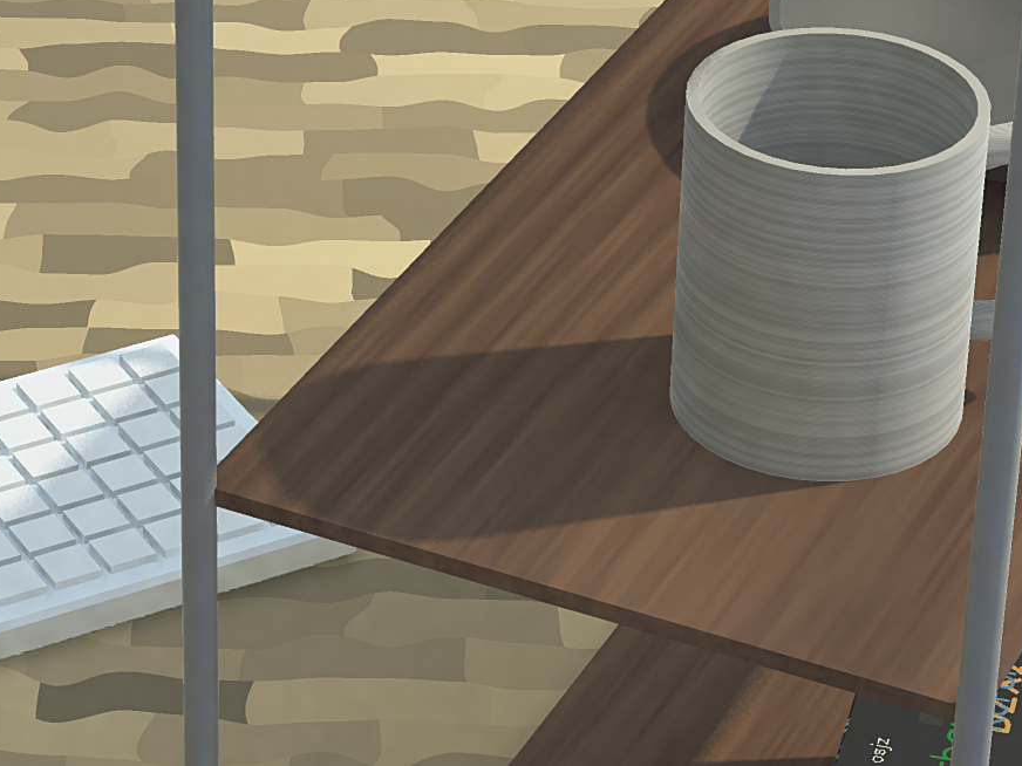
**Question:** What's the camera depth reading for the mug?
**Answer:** 108.4 centimeters

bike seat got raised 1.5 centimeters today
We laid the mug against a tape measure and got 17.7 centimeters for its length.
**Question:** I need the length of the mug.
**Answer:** 17.7 centimeters

